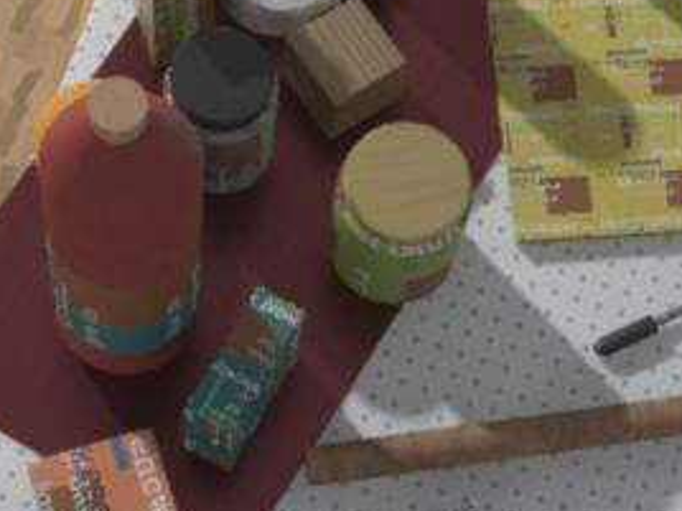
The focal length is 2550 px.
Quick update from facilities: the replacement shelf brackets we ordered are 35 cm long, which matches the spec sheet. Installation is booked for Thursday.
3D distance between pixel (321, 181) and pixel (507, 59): 15 cm
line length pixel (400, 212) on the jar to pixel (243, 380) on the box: 13 cm
